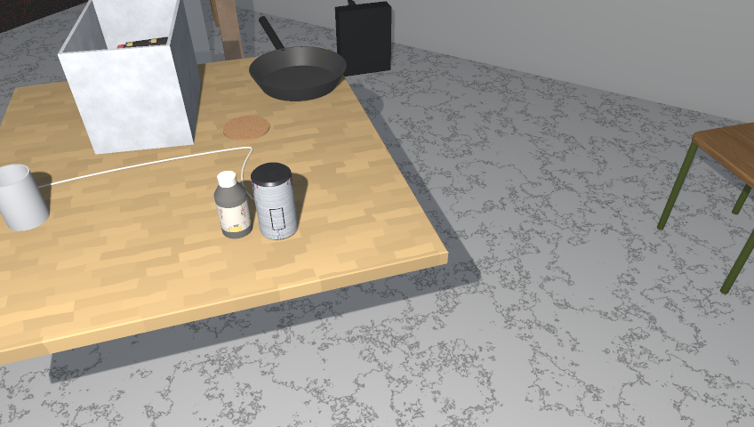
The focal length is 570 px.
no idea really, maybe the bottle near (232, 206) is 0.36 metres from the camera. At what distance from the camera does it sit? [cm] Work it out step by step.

Physical span ≈ 12.1 cm
Edge pixels: (225, 171), (238, 238)
Apparent span = √((238 - 225)² + (238 - 171)²) = 68 px
Depth = focal length · physical span / apparent span = 570 · 12.1 / 68 = 101.4 cm
